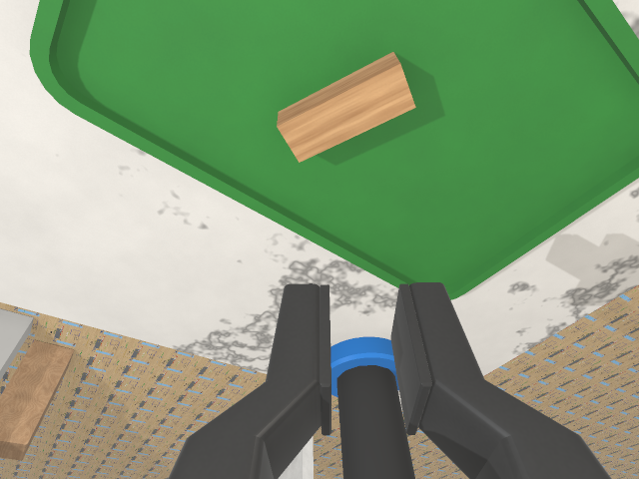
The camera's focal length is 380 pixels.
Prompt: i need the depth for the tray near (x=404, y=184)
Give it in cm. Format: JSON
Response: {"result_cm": 24.4}

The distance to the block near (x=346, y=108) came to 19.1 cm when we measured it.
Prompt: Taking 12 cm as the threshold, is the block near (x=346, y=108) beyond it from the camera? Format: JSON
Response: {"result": true}

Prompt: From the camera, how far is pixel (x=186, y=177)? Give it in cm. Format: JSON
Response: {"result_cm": 23.9}

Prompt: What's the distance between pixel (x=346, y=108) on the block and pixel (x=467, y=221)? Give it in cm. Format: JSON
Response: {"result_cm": 12.8}

